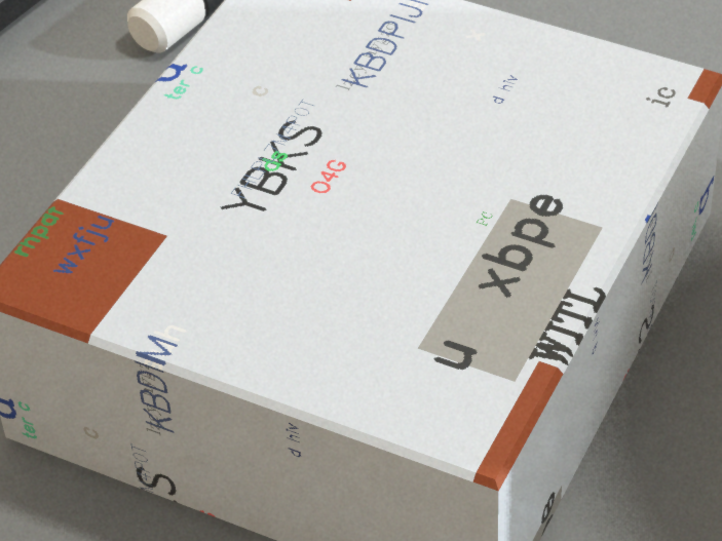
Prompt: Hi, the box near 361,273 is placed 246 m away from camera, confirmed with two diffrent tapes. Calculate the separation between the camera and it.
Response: It looks closer to 246 mm, so I'd double-check that 246 m.

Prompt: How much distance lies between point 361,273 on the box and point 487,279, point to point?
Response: ~16 mm

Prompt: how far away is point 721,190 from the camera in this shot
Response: ~294 mm

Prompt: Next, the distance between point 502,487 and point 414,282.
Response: ~32 mm

